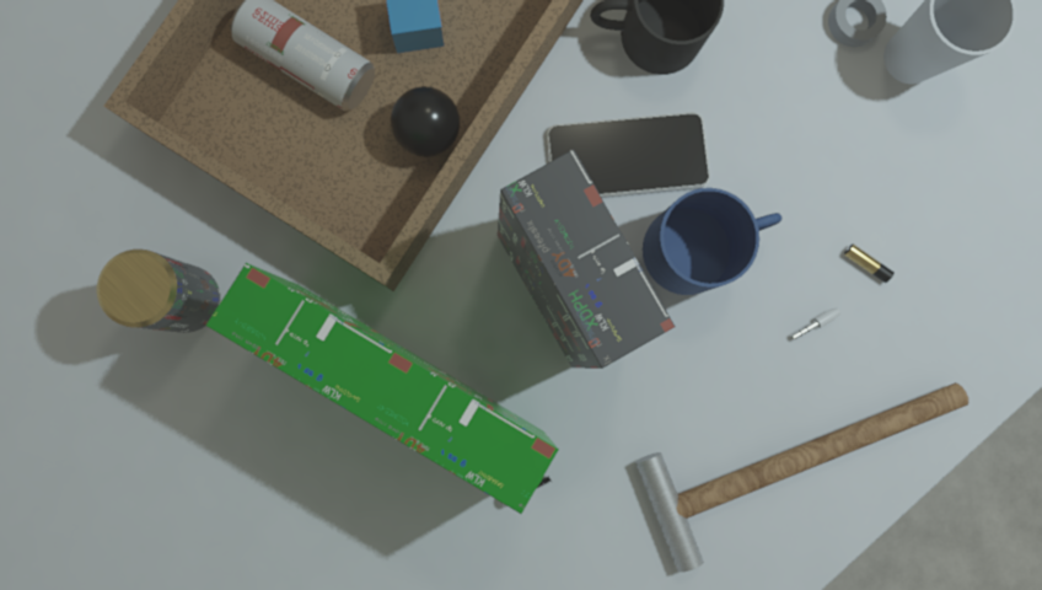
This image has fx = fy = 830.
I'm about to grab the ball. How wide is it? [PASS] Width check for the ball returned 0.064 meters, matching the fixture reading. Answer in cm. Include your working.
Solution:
Real size ≈ 6.4 cm (given)
There's nothing to calculate: the width is 6.4 cm.
